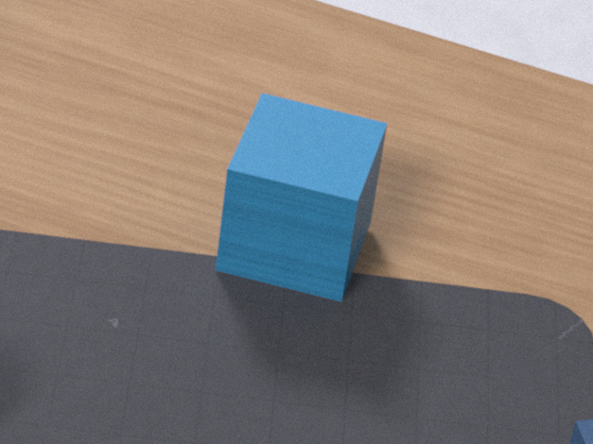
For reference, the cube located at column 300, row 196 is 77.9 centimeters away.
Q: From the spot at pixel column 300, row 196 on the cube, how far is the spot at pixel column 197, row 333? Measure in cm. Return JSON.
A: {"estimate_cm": 5.4}
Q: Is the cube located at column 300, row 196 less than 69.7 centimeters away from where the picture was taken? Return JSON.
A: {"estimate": false}
